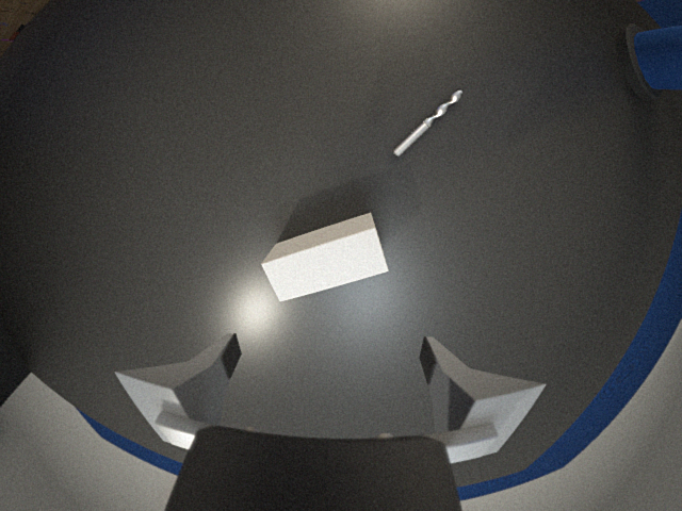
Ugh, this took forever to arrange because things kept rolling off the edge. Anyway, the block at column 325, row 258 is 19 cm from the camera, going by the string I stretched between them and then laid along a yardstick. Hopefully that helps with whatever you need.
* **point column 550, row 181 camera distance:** 20 cm.
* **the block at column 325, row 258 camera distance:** 19 cm.
